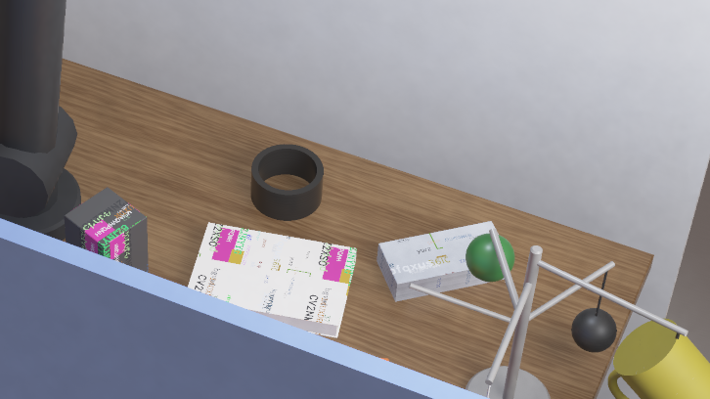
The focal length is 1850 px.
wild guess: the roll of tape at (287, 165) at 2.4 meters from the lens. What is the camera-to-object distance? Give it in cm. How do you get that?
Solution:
True size ≈ 9.0 cm
Opposite edges: (252, 181), (322, 183)
Apparent size = √((322 − 252)² + (183 − 181)²) = 70 px
Depth = focal length × true size ÷ apparent size = 1850 × 9.0 ÷ 70 = 237.9 cm
